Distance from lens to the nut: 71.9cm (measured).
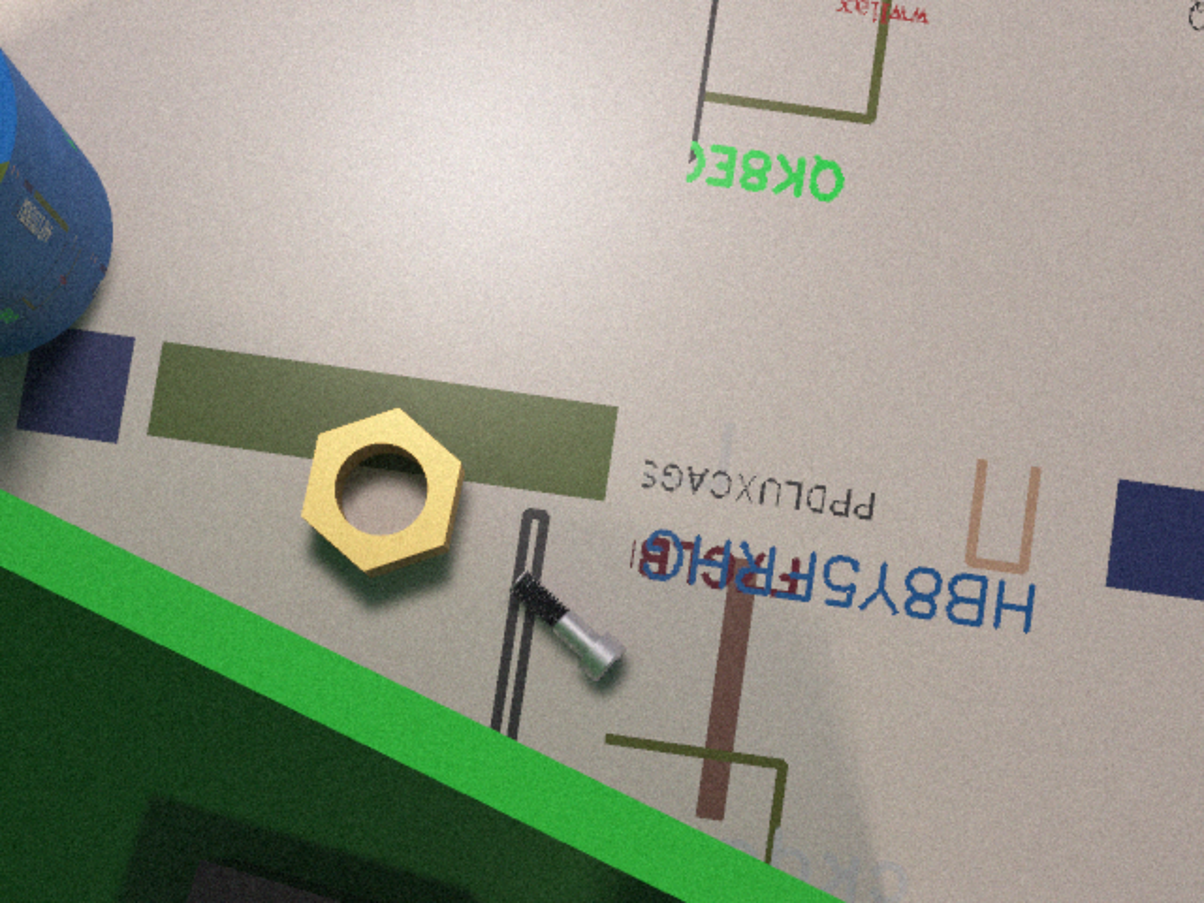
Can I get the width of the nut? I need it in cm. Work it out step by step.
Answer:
Distance ≈ 71.9 cm (as stated)
Edges: (319, 435), (448, 549)
Size in the image = √((448 - 319)² + (549 - 435)²) = 172 px
Focal length ≈ 2720 px
Physical size = distance · size in the image / focal length = 71.9 · 172 / 2720 = 4.5 cm
